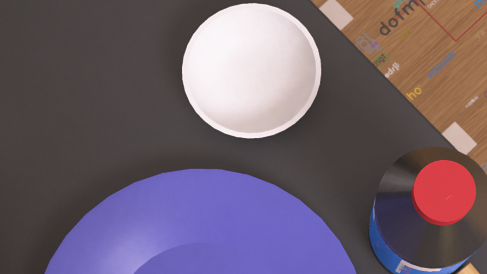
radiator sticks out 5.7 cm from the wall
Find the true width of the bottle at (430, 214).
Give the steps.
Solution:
Depth: about 61.5 cm
Edge pixels: (388, 169), (468, 257)
Apparent span = sqrt((468 - 388)^2 + (257 - 169)^2) = 119 px
Focal length: about 1200 px
True span = depth * apparent span / focal length = 61.5 * 119 / 1200 = 6.1 cm
